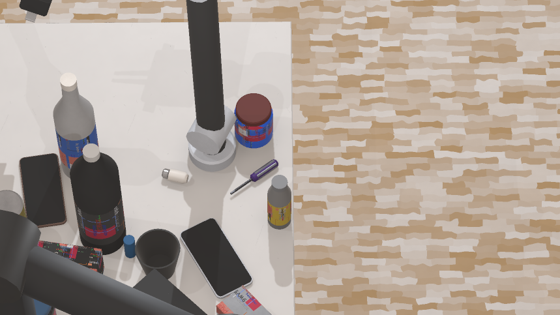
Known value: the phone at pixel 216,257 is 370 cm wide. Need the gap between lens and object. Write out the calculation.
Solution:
370 cm can't be right, so I'll go by the picture.
Physical size ≈ 7.7 cm
Endpoints: (198, 268), (233, 247)
Size in pixels = √((233 − 198)² + (268 − 247)²) = 41 px
Focal length ≈ 2130 px
Depth = focal length × physical size / size in pixels = 2130 × 7.7 / 41 = 400.0 cm
